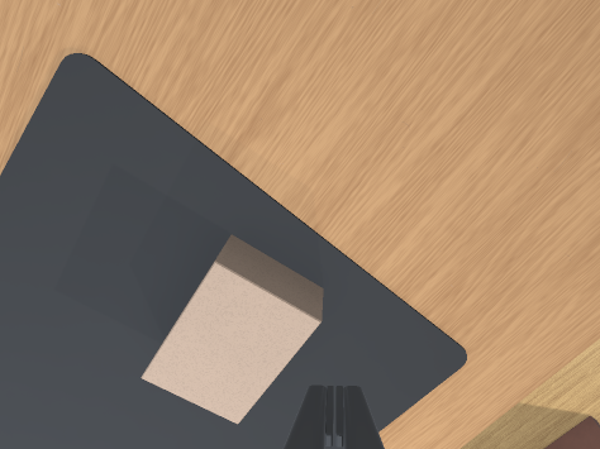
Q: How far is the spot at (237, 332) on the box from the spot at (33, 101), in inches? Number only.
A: 7.9
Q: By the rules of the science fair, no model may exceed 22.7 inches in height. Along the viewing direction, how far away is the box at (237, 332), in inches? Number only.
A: 10.6
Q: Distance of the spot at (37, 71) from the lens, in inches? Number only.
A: 10.3
